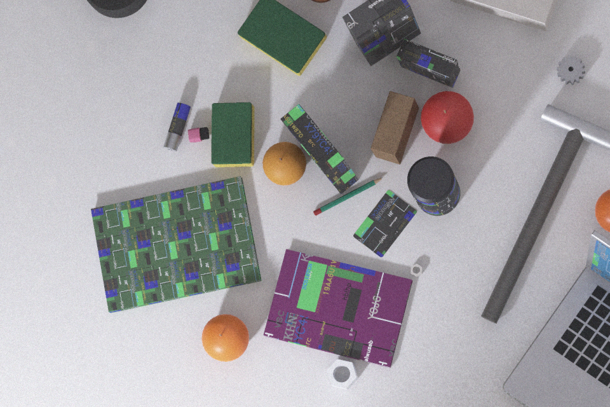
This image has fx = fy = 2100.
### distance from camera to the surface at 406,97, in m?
3.01

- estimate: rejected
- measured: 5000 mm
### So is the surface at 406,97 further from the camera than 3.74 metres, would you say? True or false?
True

